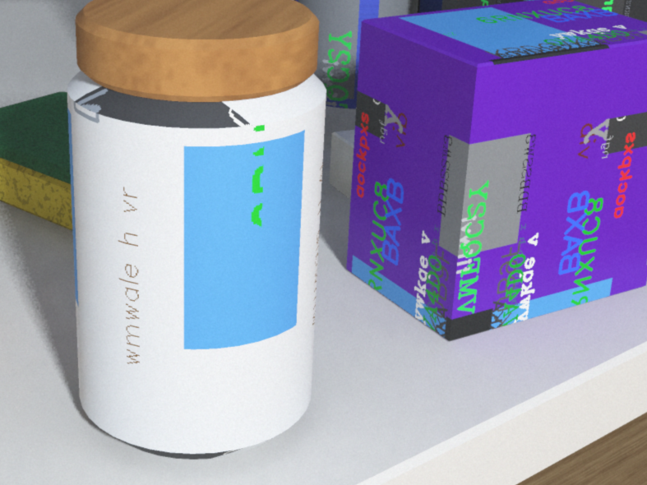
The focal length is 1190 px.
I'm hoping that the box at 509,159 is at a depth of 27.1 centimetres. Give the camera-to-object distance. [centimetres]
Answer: 37 cm
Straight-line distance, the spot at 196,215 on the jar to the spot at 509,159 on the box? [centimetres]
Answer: 12.5 cm
